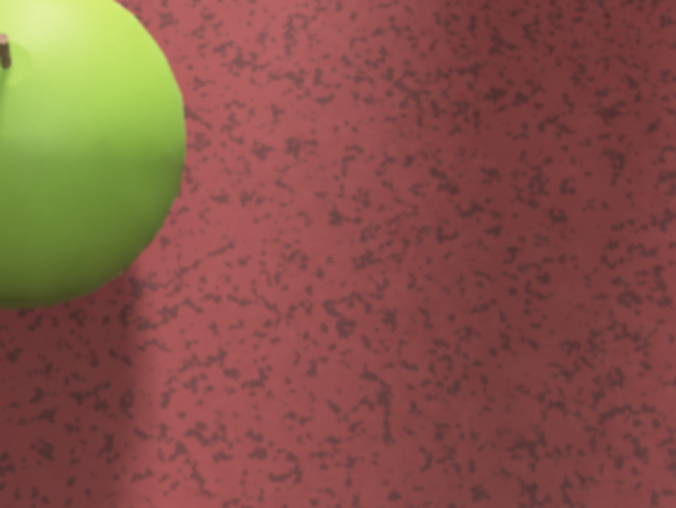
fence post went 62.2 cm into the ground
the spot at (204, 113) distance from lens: 55.2 cm
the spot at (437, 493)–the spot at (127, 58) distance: 11.4 cm
